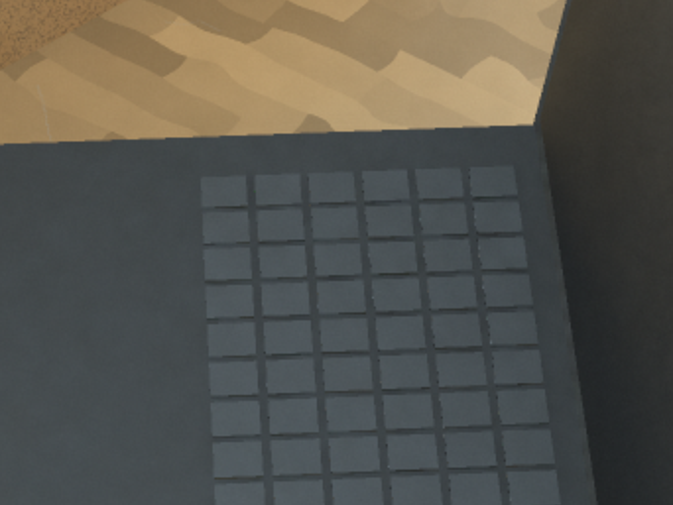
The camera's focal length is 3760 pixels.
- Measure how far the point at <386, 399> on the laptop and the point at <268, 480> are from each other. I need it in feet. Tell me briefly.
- They're about 0.2 ft apart.
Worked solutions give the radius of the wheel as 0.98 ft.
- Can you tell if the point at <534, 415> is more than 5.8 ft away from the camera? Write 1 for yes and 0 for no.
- 0
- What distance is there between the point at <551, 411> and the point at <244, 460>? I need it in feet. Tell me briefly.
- Around 0.3 ft, point to point.
